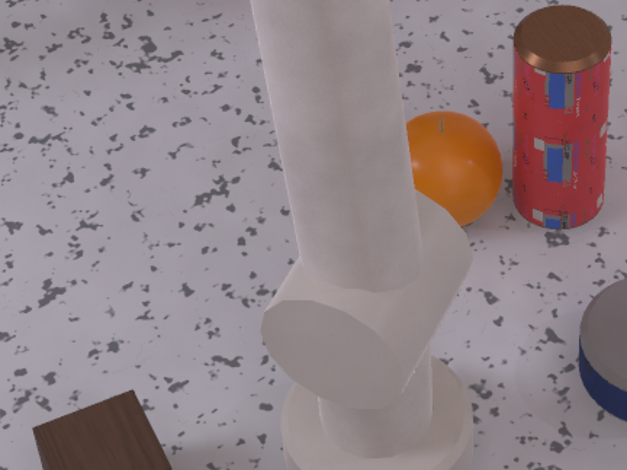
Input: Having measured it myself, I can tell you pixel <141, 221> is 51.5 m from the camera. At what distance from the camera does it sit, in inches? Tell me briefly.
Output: I think there's been a mix-up: it looks like 51.5 inches, not 51.5 m.
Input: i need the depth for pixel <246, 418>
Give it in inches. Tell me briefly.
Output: Approximately 47.6 inches.
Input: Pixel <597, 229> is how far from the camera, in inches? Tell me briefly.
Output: Close to 50.5 inches.
